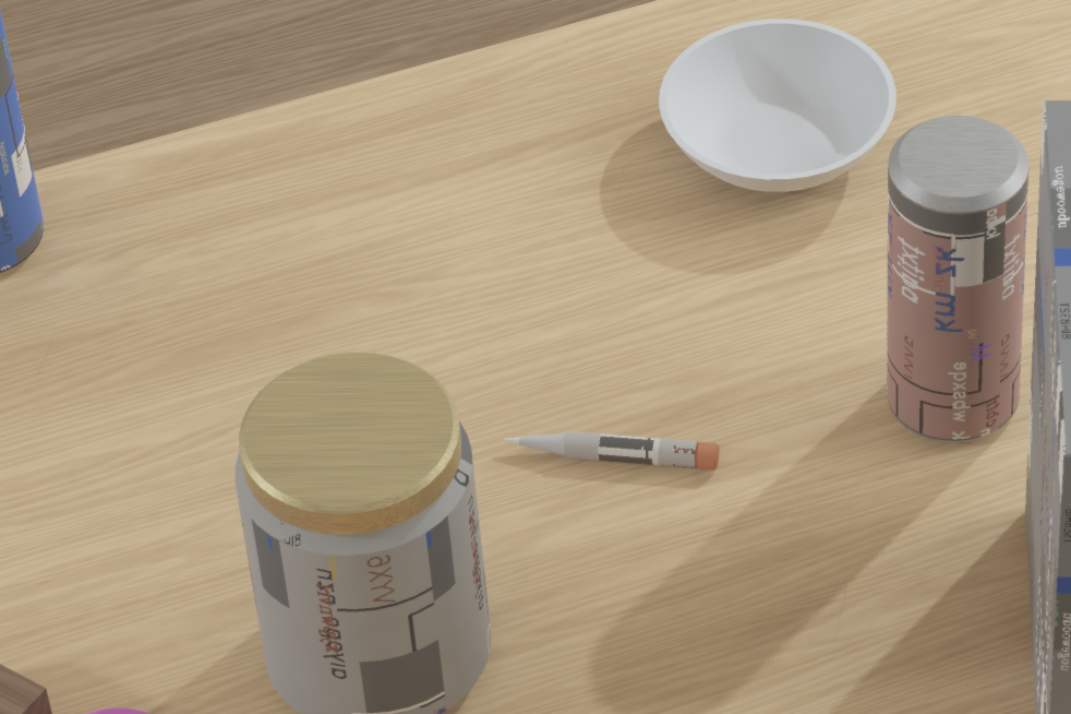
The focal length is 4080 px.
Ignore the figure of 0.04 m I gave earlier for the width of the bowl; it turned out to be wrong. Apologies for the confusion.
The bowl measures 0.1 m across.
